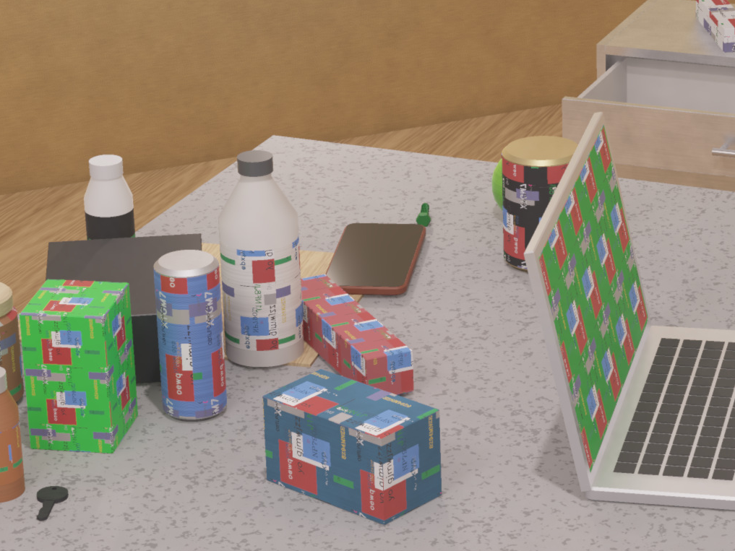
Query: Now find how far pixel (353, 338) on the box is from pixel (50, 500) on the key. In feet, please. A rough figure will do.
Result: Roughly 1 foot.
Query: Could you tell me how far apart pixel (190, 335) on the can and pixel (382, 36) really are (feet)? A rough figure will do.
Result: Roughly 11 feet.
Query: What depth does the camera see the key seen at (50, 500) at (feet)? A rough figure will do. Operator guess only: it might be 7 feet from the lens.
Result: Roughly 8 feet.
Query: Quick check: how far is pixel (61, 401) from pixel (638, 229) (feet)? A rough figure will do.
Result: Roughly 2 feet.
